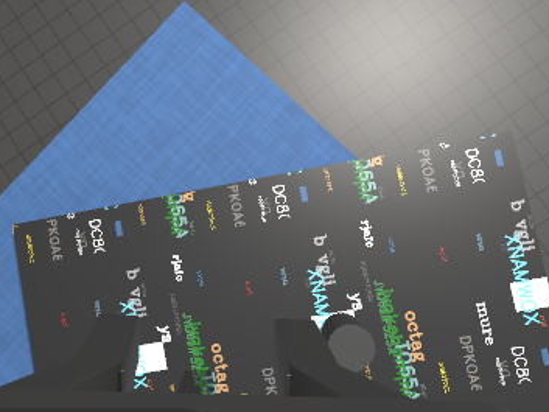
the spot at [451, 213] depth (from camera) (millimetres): 228
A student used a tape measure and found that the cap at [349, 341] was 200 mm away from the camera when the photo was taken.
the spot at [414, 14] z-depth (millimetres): 229
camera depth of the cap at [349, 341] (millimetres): 200
